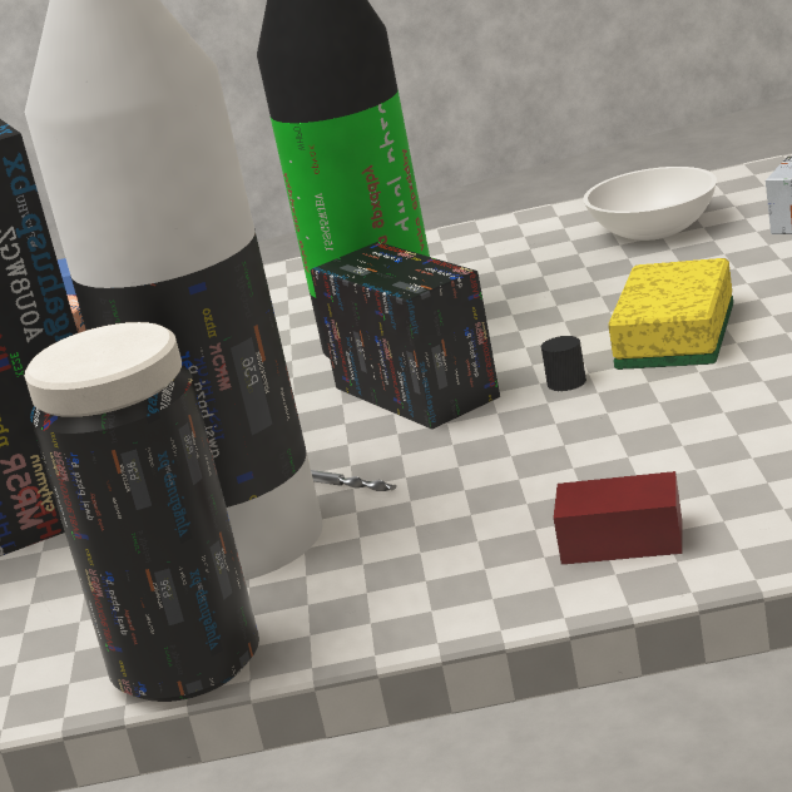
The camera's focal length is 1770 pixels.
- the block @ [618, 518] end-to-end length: 0.06 metres
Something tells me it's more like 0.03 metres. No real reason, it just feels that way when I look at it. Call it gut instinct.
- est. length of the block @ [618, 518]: 0.06 metres
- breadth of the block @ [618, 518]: 0.04 metres
